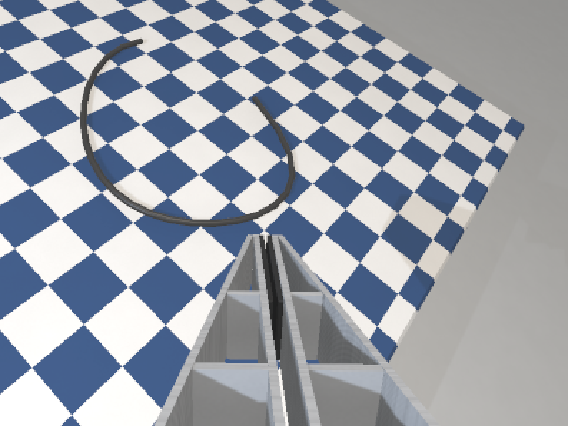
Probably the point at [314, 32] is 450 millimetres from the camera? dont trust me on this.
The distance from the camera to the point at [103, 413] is 165 millimetres.
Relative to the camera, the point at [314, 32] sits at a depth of 361 millimetres.
